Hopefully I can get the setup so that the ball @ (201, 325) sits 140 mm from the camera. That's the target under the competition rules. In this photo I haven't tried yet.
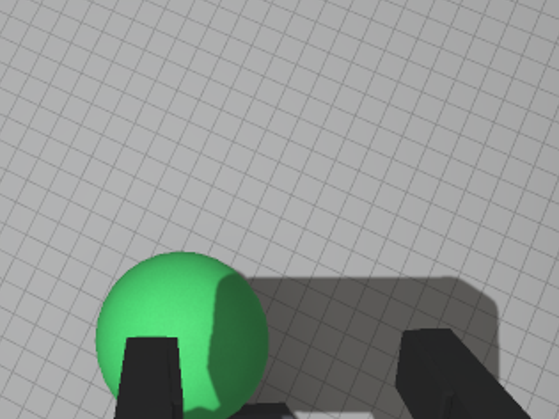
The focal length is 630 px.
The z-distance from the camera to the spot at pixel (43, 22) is 283 mm.
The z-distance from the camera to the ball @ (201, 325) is 215 mm.
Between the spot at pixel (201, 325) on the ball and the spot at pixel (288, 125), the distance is 112 mm.
